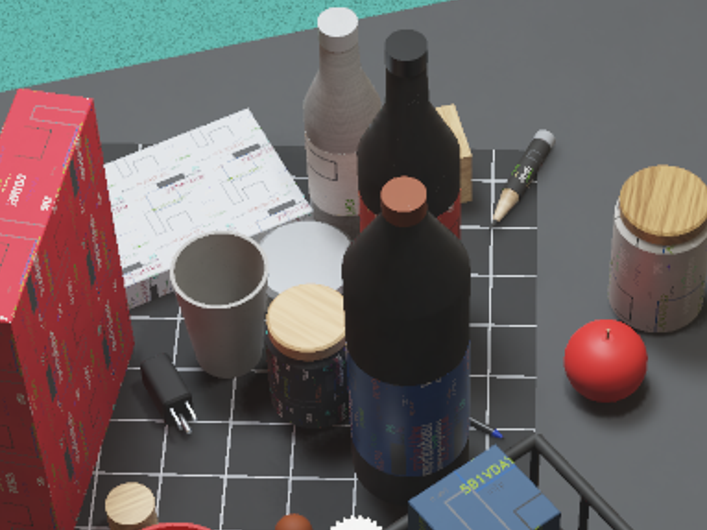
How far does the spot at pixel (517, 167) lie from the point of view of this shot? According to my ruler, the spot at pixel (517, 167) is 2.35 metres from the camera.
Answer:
2.35 metres.
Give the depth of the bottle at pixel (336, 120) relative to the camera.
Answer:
2.19 metres.
